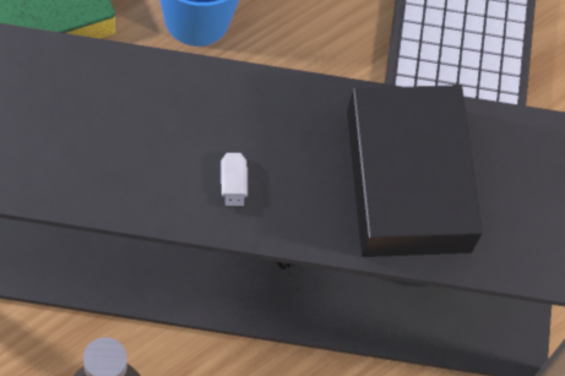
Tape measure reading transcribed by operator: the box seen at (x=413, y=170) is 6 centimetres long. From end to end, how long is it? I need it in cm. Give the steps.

Real size = 6.0 cm (as stated)
So the length is 6.0 cm.
